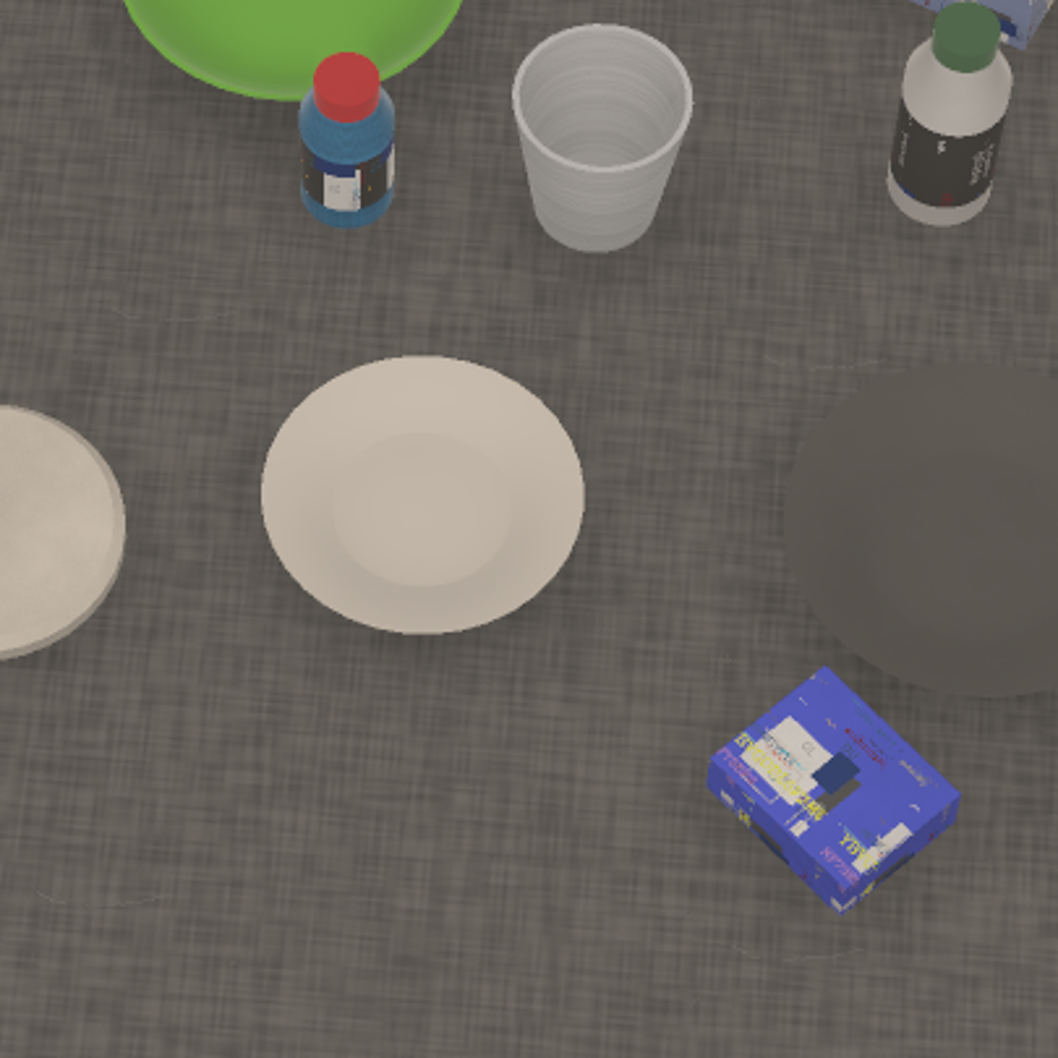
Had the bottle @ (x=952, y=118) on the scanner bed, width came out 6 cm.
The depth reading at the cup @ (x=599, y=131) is 291 cm.
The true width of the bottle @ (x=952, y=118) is 6 cm.
